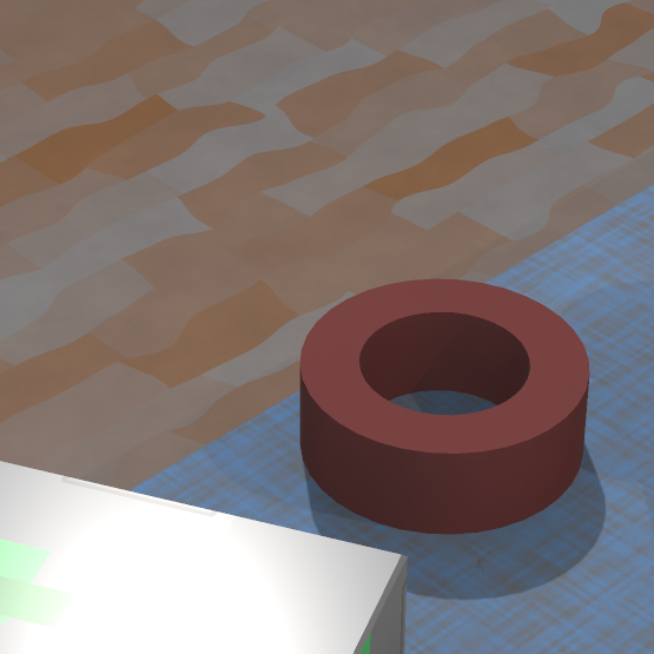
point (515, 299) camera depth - 494 mm
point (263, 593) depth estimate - 413 mm
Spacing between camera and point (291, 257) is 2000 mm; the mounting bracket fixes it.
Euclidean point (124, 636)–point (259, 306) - 1536 mm
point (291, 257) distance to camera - 2000 mm
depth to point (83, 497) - 440 mm
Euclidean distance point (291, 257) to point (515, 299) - 1500 mm
